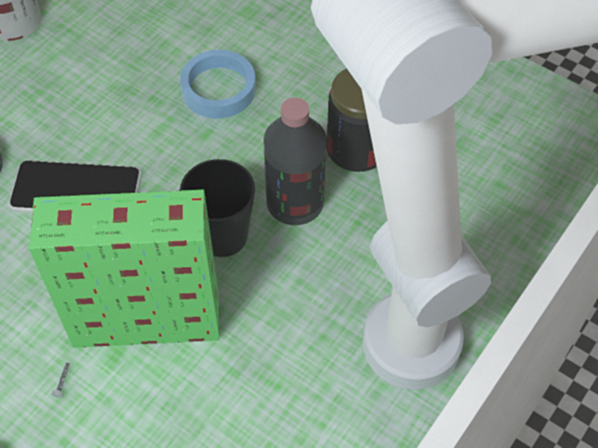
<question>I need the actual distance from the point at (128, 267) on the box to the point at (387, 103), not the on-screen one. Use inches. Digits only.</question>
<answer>16.6</answer>
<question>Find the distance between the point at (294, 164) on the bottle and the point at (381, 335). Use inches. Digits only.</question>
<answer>8.1</answer>
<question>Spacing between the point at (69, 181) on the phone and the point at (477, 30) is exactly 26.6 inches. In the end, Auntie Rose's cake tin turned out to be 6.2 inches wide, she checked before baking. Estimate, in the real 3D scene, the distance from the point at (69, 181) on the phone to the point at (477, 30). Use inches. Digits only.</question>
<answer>26.6</answer>
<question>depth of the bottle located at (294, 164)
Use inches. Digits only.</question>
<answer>39.2</answer>
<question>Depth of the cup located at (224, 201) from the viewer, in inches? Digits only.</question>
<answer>42.3</answer>
